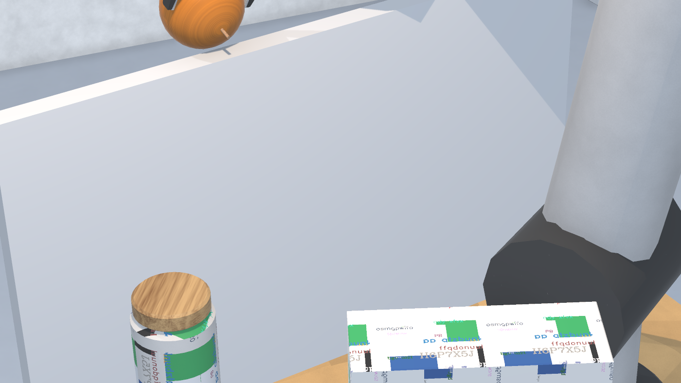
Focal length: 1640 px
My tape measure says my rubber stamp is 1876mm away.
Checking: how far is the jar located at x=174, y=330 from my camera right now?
About 1176mm

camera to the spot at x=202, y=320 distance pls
About 1185mm

